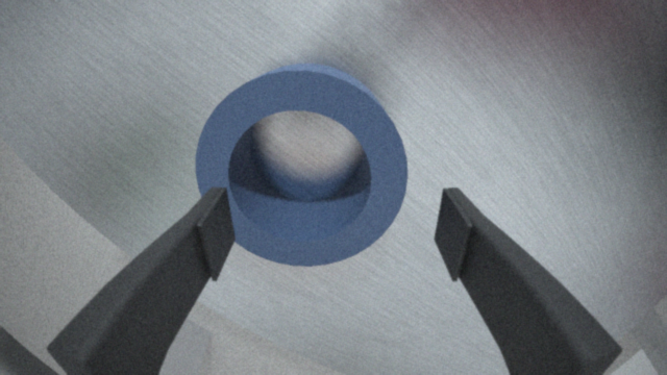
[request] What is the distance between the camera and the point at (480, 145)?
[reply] 201 millimetres.
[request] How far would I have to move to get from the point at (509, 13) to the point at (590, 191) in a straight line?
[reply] roughly 176 millimetres
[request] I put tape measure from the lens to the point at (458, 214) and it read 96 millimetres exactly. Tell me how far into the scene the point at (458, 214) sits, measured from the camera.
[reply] 96 millimetres from the camera.
